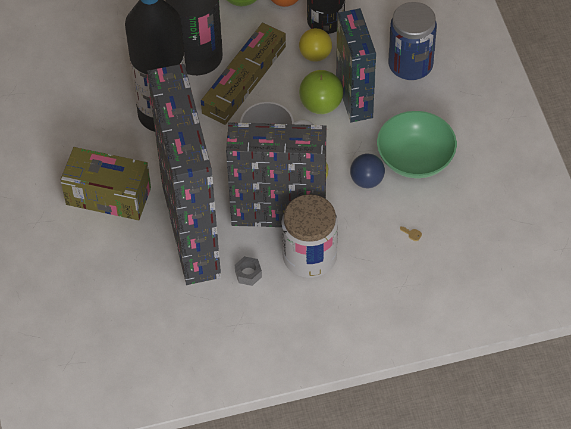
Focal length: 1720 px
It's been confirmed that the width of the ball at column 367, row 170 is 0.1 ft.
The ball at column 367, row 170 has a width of 0.1 ft.
